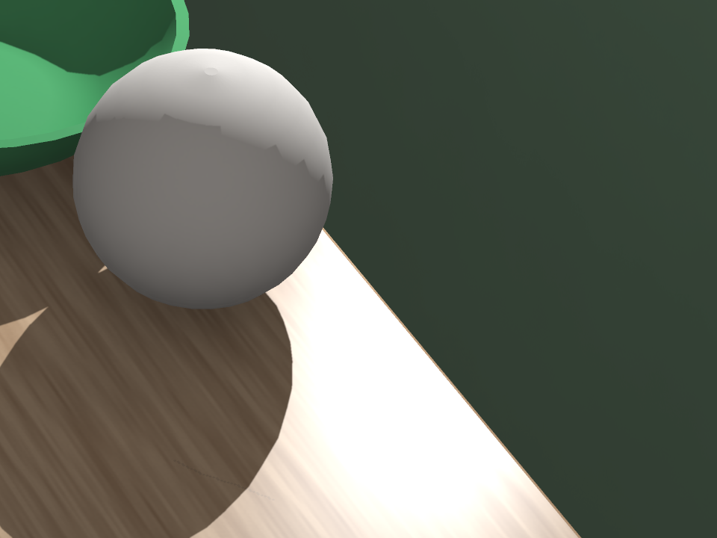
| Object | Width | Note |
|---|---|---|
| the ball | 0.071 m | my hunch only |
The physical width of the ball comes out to 0.056 m.
